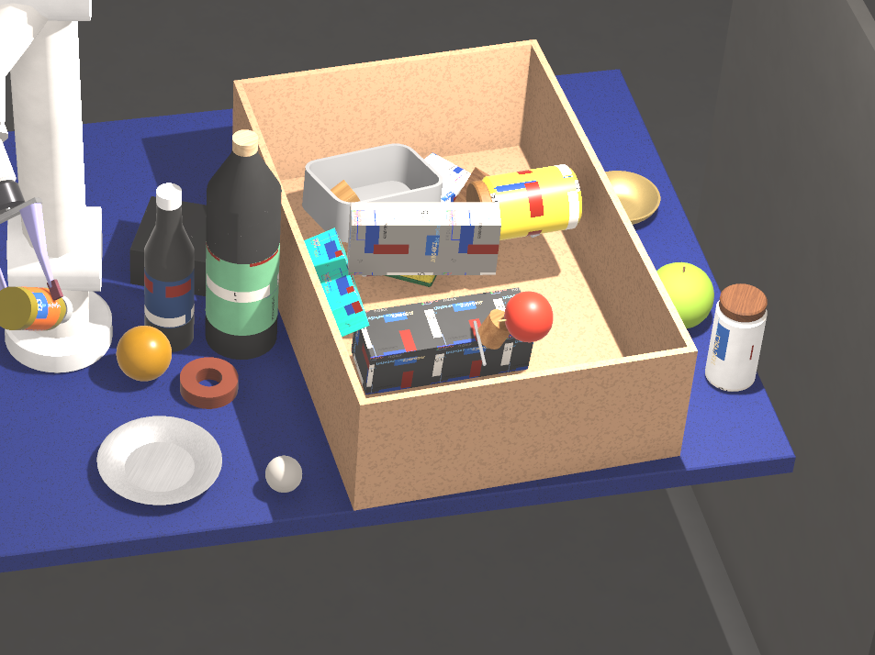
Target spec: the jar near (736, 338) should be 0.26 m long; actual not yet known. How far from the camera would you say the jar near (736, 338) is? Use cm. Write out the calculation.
True span ≈ 13.5 cm
Edge pixels: (726, 389), (746, 284)
Apparent span = sqrt((746 - 726)^2 + (389 - 284)^2) = 107 px
Focal length ≈ 2900 px
Depth = focal length * true span / apparent span = 2900 * 13.5 / 107 = 365.9 cm
